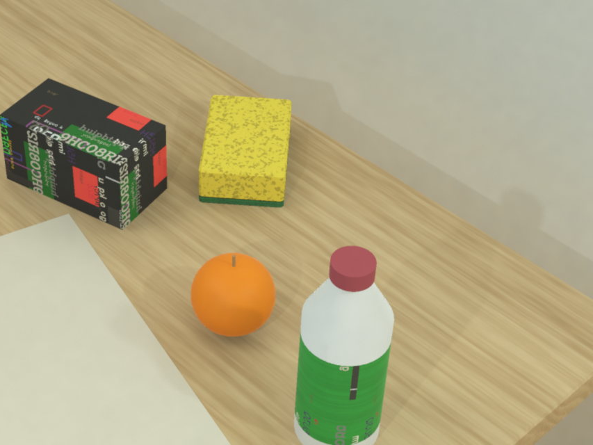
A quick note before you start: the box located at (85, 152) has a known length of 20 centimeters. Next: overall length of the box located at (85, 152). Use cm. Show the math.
Actual size = 20.0 cm, as given
No estimate is needed, so the answer is 20.0 cm.
